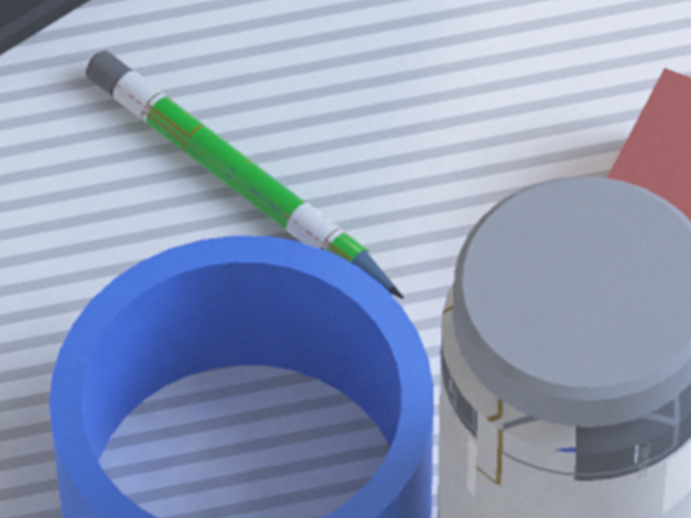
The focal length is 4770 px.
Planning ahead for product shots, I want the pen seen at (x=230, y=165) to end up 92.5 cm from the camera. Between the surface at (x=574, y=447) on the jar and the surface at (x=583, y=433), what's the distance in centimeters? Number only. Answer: 0.4
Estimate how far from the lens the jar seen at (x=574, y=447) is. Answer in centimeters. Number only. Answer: 102.2
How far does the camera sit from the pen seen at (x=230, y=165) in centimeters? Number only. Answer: 121.2
